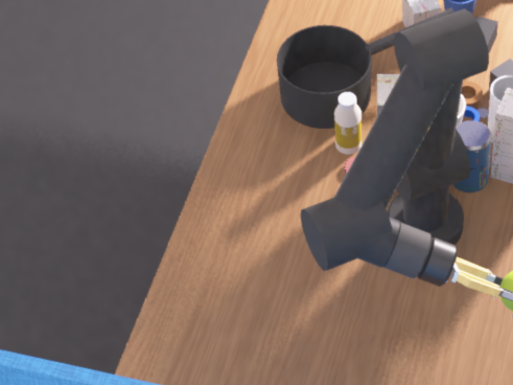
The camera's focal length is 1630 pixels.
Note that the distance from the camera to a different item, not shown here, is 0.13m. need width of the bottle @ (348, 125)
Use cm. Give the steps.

Distance from the camera: about 282.4 cm
Edges: (334, 122), (360, 122)
Span in pixels = 360 - 334 = 26 px
Real span = distance from the camera * span in pixels / focal length = 282.4 * 26 / 1630 = 4.5 cm
